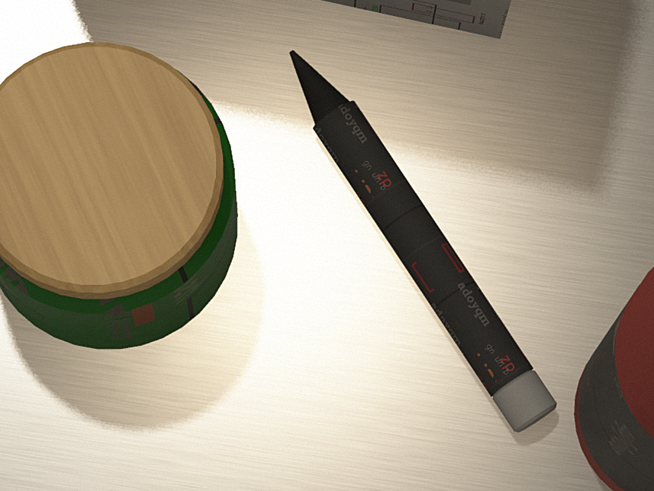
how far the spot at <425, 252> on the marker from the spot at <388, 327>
3 cm
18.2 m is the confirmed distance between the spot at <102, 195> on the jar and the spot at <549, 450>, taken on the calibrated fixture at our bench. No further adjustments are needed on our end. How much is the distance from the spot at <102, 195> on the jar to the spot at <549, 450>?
That 18.2 m doesn't fit this picture. I'd estimate 18.2 cm.
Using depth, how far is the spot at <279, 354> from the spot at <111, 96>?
12.5 cm
